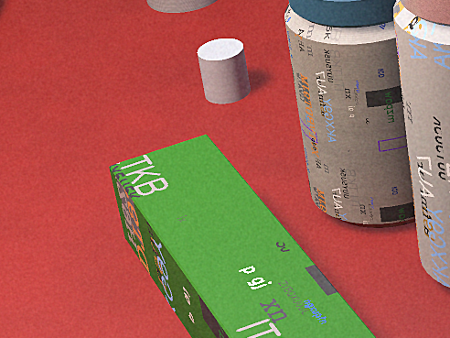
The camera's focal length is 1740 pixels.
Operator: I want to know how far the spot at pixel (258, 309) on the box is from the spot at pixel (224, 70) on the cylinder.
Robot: 24.2 cm
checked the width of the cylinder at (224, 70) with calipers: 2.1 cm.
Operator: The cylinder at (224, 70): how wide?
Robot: 2.1 cm
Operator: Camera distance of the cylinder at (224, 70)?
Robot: 81.3 cm
